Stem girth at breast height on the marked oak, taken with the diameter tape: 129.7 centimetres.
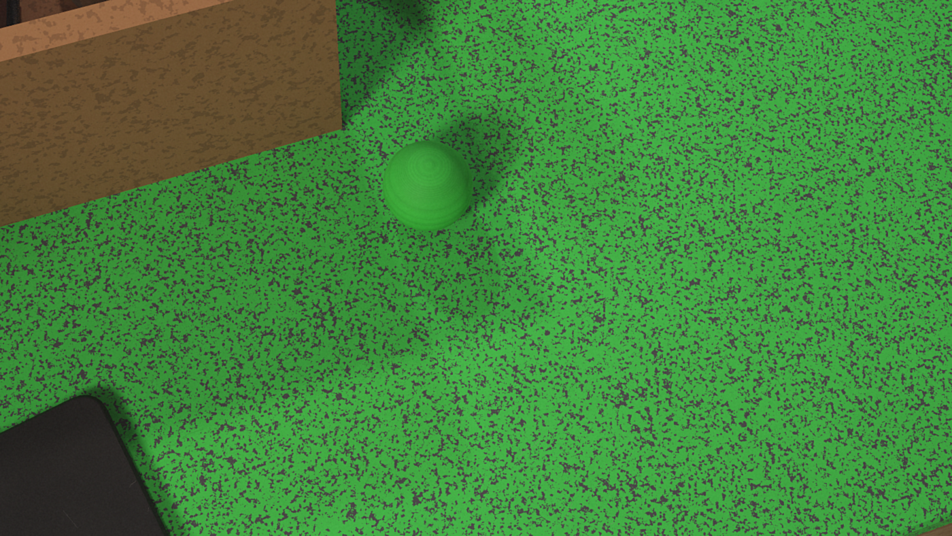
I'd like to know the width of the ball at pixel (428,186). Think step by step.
Distance ≈ 58.4 cm
Edge pixels: (383, 185), (472, 185)
Apparent size = 472 − 383 = 89 px
Focal length ≈ 1350 px
Actual size = distance × apparent size ÷ focal length = 58.4 × 89 ÷ 1350 = 3.9 cm
